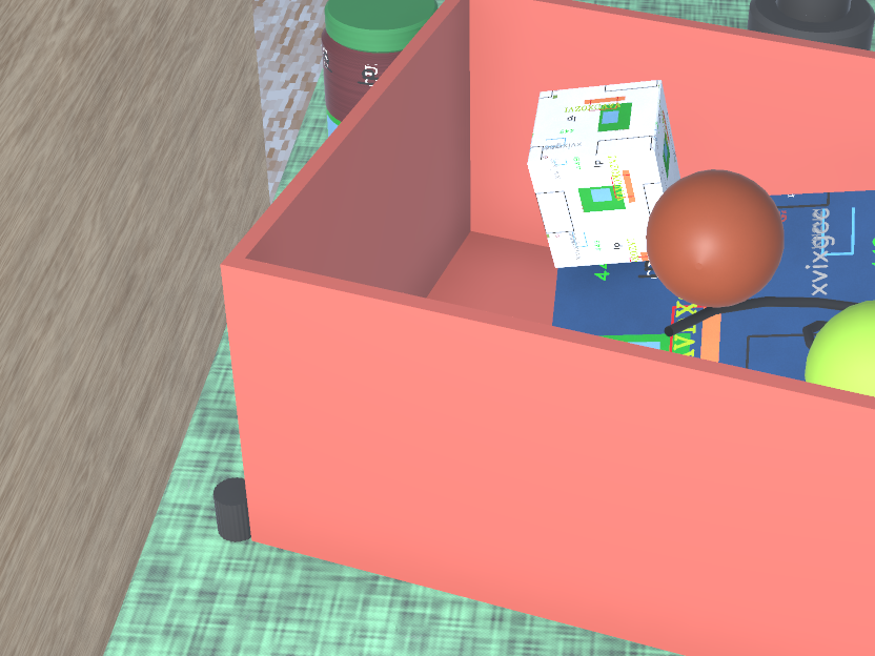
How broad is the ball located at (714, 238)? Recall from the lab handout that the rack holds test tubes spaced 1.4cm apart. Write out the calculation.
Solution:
Distance from the camera ≈ 80.7 cm
Edge pixels: (653, 207), (775, 268)
Span in the image = √((775 - 653)² + (268 - 207)²) = 136 px
Focal length ≈ 1700 px
Physical span = distance from the camera × span in the image / focal length = 80.7 × 136 / 1700 = 6.5 cm
